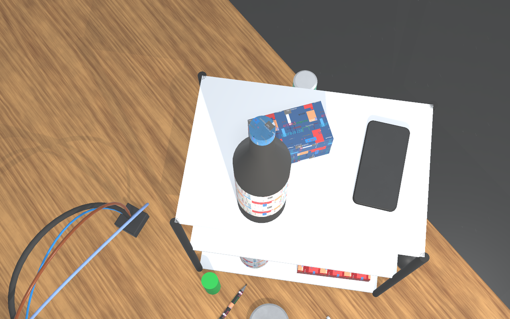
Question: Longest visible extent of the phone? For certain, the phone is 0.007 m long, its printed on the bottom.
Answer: Roughly 0.143 m. The 0.007 m figure must have the wrong number or unit.

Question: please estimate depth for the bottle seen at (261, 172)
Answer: 0.791 m

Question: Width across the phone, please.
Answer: 0.069 m

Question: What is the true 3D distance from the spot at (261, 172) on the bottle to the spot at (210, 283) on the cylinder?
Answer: 0.572 m

